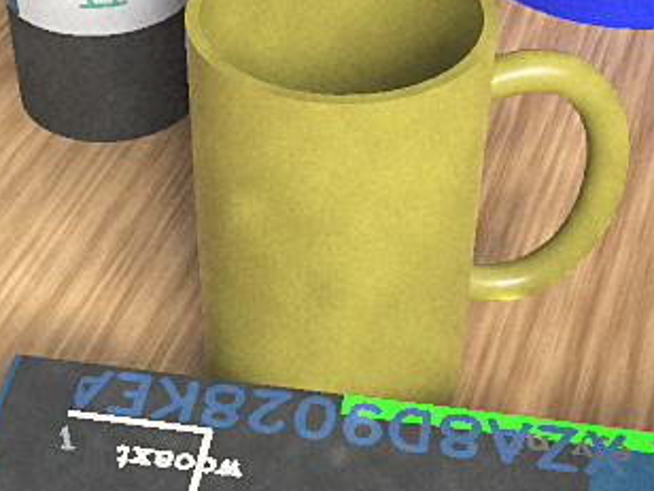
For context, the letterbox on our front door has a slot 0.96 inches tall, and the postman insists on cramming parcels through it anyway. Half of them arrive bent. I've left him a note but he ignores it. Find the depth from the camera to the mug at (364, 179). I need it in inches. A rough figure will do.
12 inches

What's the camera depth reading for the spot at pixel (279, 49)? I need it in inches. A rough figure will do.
14 inches

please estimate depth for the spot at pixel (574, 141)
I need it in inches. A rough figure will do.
18 inches

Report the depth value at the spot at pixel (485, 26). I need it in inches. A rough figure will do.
12 inches

